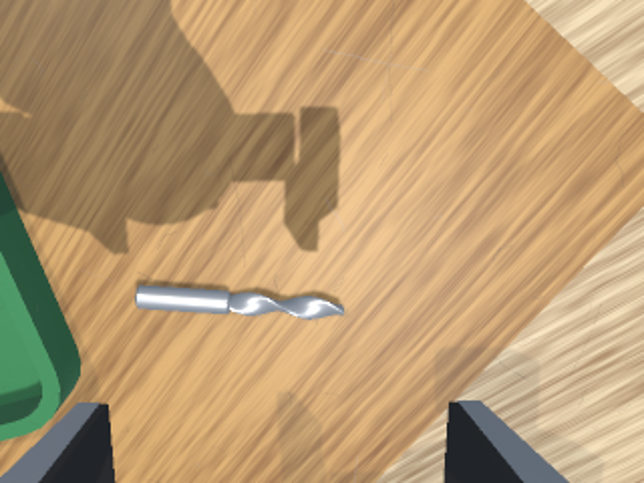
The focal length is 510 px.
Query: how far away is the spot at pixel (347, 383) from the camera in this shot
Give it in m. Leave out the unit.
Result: 0.22
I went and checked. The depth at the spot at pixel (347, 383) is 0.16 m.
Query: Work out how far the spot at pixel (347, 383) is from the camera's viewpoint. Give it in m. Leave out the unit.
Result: 0.16
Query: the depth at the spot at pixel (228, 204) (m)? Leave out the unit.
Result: 0.14
